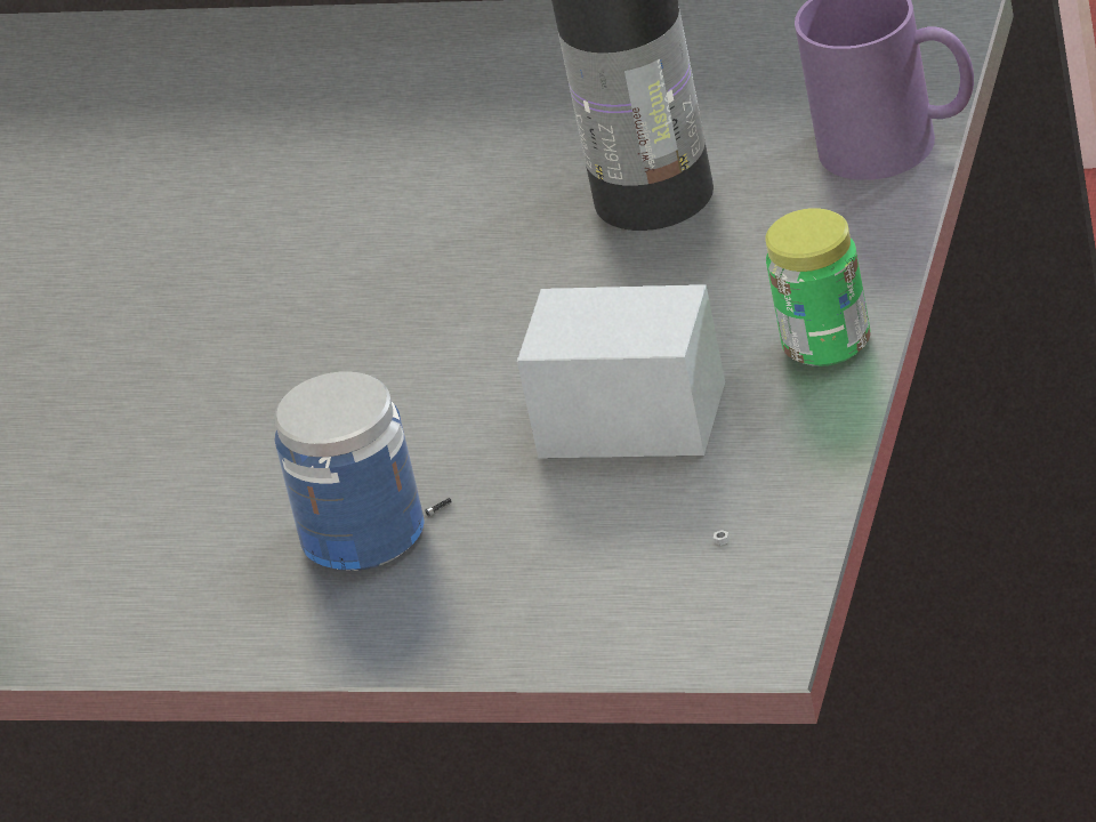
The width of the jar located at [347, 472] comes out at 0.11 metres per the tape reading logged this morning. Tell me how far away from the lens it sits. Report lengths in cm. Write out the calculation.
True size ≈ 11.0 cm (your figure)
Edge pixels: (286, 485), (409, 456)
Size in the image = √((409 - 286)² + (485 - 456)²) = 126 px
Focal length ≈ 6290 px
Depth = focal length · true size / size in the image = 6290 · 11.0 / 126 = 549.1 cm
